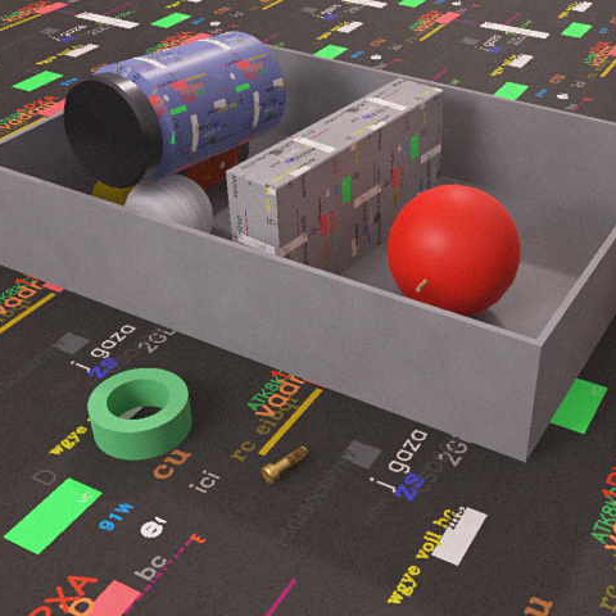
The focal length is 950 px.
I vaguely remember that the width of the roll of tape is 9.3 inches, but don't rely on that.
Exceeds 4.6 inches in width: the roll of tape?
No
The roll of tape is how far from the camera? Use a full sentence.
Measured from the camera, the roll of tape is 18.5 inches away.
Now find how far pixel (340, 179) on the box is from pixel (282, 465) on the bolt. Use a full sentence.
As the crow flies, pixel (282, 465) on the bolt to pixel (340, 179) on the box is 7.5 inches.
